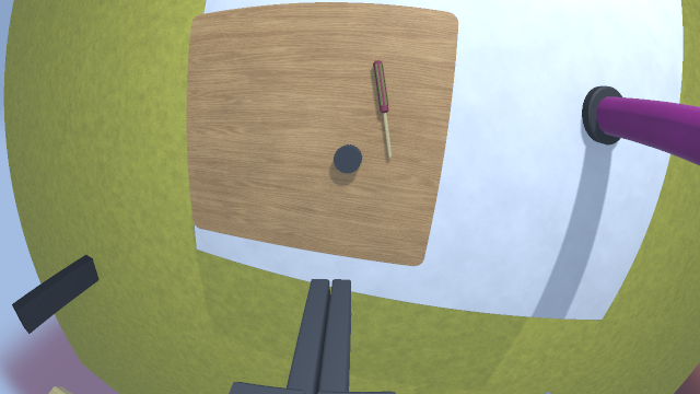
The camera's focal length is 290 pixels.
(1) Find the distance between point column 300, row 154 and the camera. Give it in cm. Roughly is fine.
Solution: 42 centimetres
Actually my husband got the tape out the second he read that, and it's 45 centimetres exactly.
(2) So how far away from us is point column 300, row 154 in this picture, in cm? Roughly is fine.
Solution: 45 centimetres
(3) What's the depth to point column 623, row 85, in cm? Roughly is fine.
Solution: 32 centimetres
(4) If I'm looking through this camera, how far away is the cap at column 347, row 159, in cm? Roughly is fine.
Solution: 42 centimetres
